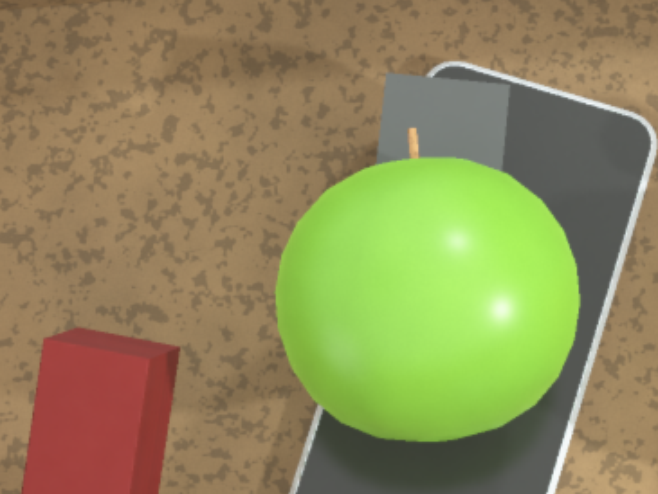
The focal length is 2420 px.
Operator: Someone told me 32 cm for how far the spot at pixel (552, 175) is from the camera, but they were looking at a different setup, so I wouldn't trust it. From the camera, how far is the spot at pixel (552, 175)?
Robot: Roughly 73.8 cm.
